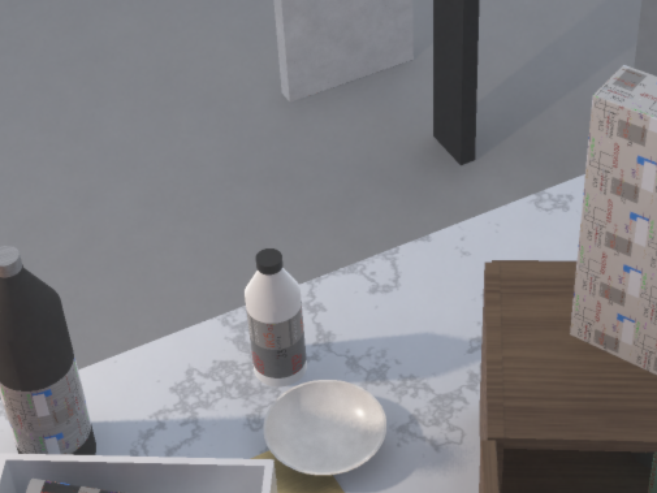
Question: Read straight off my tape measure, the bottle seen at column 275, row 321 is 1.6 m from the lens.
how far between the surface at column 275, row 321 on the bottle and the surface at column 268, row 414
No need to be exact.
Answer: 0.1 m

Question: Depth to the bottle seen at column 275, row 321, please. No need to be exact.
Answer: 1.6 m

